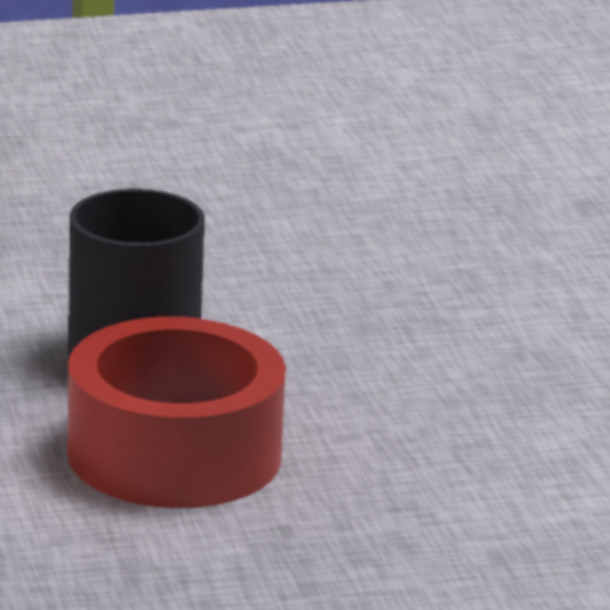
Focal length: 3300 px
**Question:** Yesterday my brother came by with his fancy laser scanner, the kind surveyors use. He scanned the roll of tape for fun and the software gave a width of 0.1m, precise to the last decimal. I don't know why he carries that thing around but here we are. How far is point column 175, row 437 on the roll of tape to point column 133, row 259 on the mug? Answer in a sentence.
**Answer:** In the real scene, point column 175, row 437 on the roll of tape and point column 133, row 259 on the mug are separated by 0.13m, point to point.

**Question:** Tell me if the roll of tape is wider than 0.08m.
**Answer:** Yes

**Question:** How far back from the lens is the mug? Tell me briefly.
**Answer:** The depth of the mug is 1.61m.

